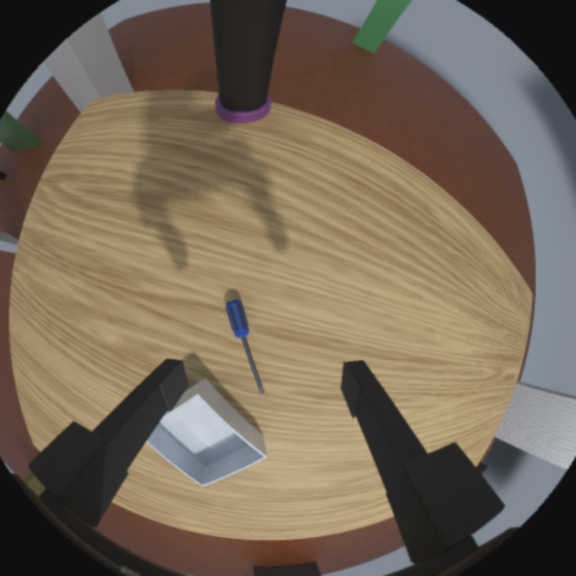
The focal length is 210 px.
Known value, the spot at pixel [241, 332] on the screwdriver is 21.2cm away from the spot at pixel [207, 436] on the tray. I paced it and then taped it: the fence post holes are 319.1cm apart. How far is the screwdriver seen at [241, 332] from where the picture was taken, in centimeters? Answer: 27.6cm
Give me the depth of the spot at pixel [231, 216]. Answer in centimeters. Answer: 29.8cm
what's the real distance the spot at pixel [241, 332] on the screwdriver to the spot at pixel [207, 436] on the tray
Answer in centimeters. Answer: 21.2cm
